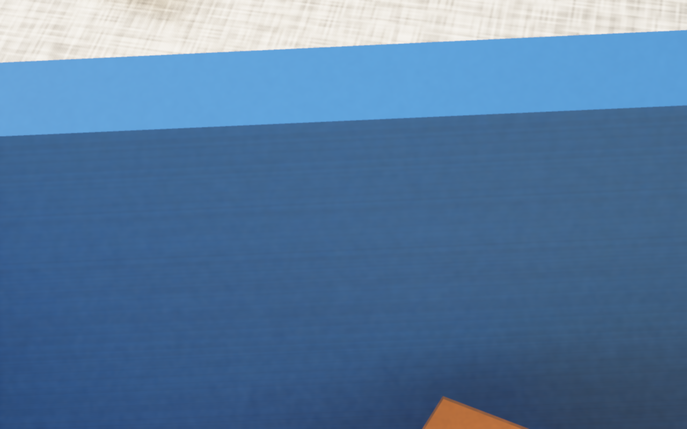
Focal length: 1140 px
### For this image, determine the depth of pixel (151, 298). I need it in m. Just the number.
0.168

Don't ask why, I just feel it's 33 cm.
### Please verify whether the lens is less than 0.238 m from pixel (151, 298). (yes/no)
Yes

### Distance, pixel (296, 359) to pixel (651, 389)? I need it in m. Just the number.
0.061

